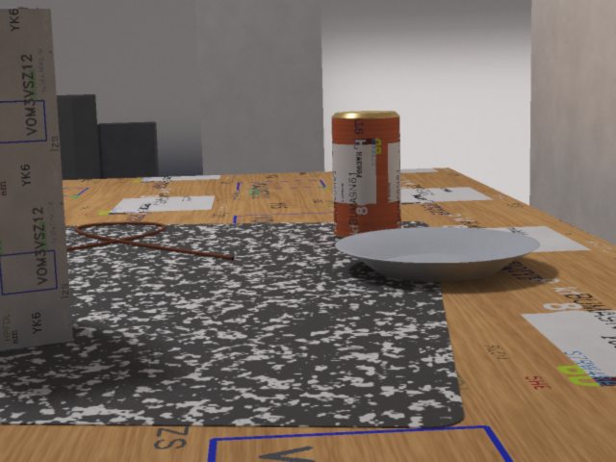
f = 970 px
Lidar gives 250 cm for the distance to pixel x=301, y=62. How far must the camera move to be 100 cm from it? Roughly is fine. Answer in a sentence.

Going by the figure you gave, it's 150 cm.

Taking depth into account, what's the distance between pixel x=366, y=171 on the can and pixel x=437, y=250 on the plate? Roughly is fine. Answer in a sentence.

It comes to 10 cm.

